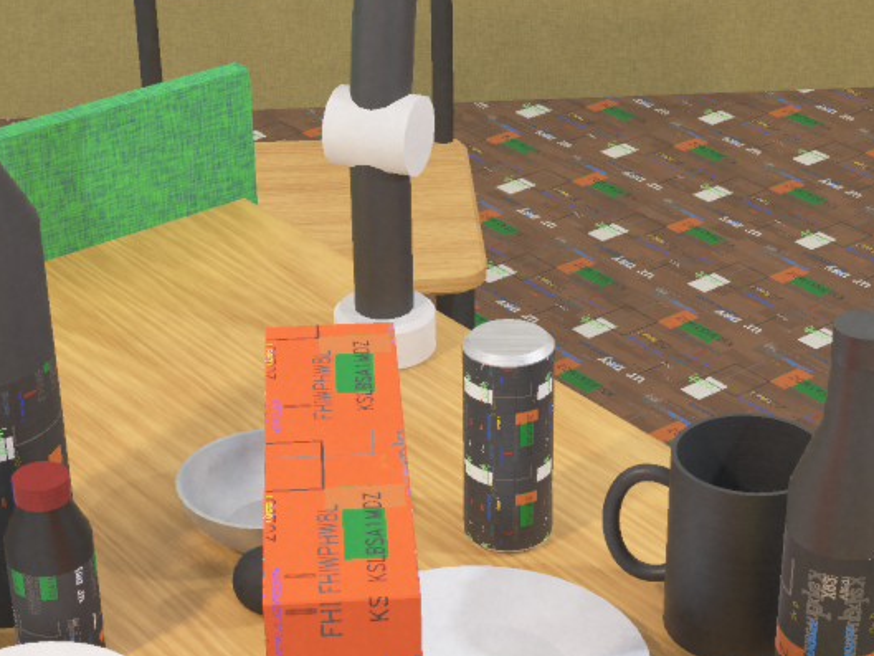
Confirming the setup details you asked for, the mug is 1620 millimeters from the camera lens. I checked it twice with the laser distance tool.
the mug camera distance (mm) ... 1620
